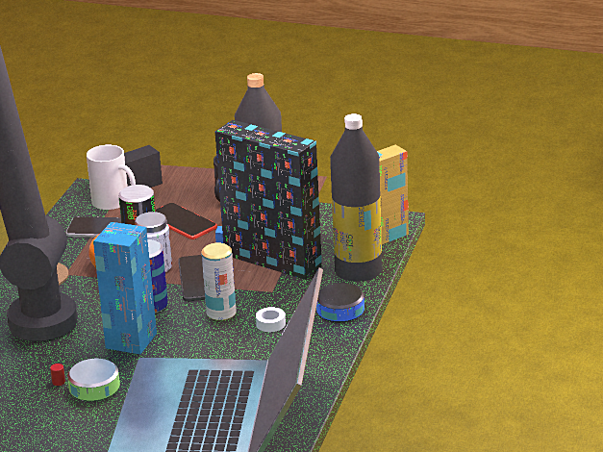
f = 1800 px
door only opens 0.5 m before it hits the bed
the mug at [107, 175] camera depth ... 3.5 m.
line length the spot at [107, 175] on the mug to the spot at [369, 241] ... 0.6 m.
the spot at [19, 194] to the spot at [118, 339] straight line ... 0.3 m.
